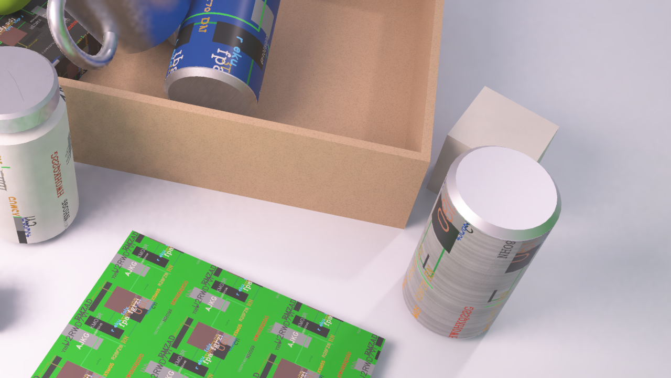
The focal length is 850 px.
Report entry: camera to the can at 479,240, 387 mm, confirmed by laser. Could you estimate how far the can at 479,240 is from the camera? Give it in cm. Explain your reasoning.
Distance = 38.7 cm (from the question)
So the depth is 38.7 cm.
